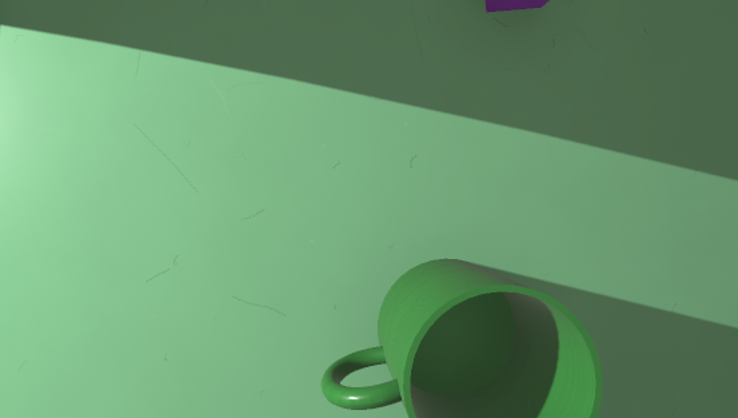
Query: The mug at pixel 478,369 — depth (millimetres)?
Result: 334 millimetres
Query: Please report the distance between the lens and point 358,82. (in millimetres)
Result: 328 millimetres
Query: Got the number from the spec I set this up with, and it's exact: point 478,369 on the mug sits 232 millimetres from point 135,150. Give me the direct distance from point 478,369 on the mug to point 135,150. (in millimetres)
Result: 232 millimetres
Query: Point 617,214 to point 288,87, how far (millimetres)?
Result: 202 millimetres
